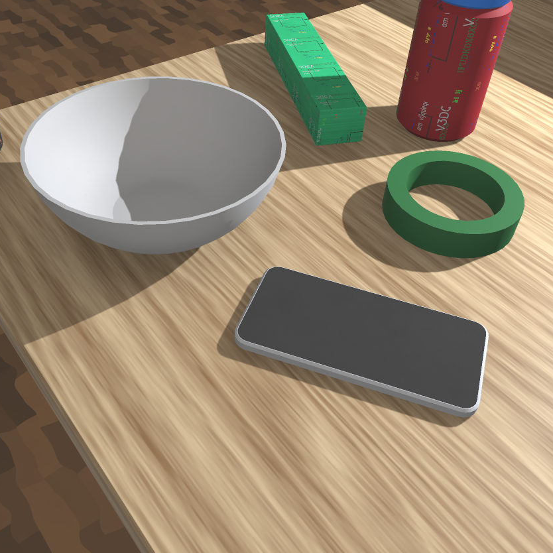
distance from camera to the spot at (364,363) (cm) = 39.4
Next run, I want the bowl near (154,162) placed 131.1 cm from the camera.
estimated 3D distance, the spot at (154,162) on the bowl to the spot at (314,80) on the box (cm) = 17.2
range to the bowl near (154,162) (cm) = 52.4
